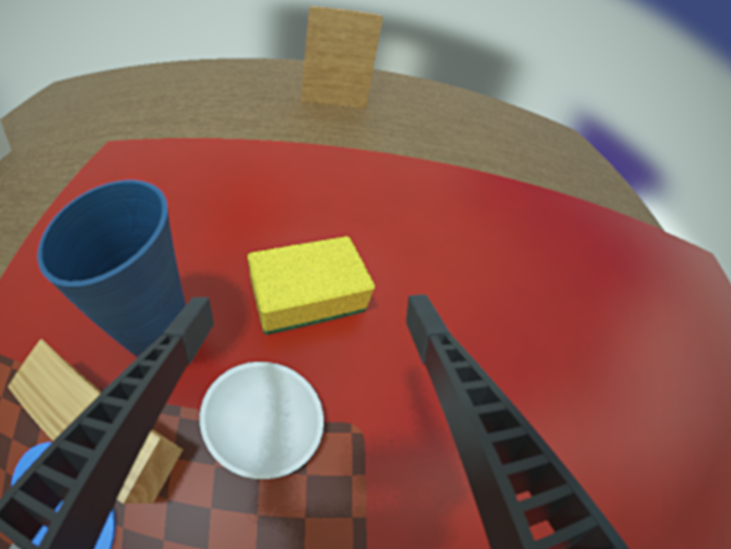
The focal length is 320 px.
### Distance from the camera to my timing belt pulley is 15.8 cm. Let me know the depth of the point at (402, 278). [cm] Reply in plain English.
The depth is 30cm.

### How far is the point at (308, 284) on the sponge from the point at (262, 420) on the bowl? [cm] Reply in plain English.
approx 10.3cm

